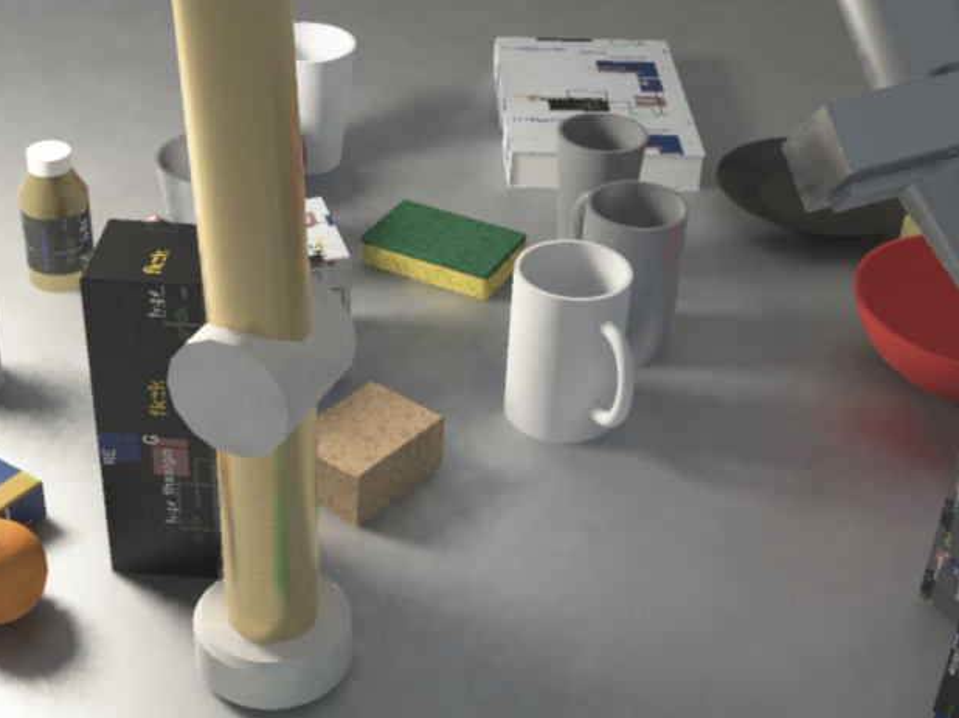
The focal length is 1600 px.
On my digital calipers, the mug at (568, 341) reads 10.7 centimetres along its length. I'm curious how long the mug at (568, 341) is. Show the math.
Real span ~ 10.7 cm, as given
There's nothing to calculate: the length is 10.7 cm.
